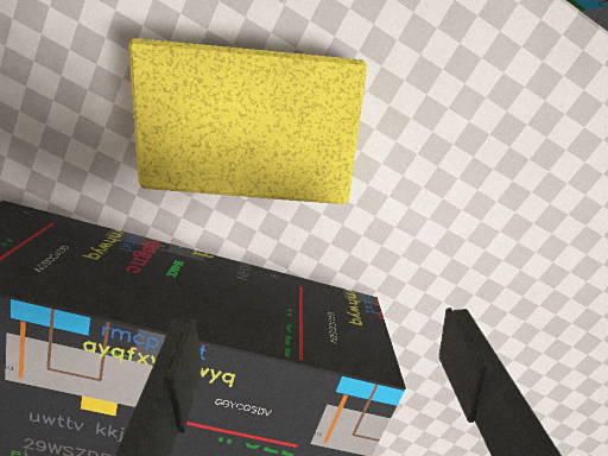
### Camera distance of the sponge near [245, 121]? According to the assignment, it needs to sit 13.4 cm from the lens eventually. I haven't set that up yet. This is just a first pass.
17.1 cm

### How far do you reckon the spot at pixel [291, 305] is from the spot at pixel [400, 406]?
12.9 cm

